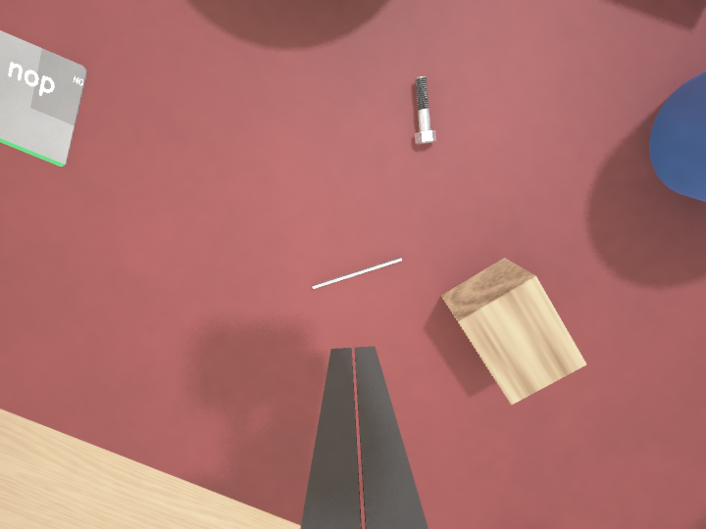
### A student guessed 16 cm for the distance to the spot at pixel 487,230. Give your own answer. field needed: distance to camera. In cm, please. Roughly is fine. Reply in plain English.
The camera is 21 cm from the spot at pixel 487,230.

